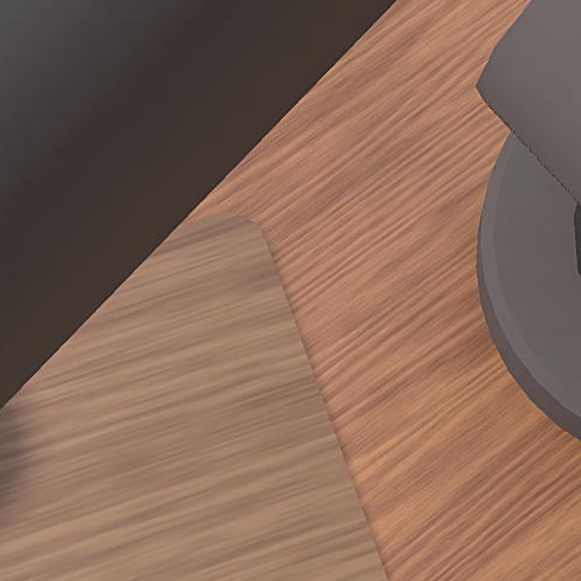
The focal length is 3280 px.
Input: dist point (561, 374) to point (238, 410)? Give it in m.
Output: about 0.109 meters
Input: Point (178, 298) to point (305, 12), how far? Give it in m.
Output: about 0.735 meters
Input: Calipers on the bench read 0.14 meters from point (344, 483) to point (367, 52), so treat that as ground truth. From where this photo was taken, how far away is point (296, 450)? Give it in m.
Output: about 1.004 meters
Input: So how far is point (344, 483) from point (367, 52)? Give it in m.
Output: 0.14 meters
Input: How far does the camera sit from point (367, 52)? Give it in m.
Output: about 1.04 meters
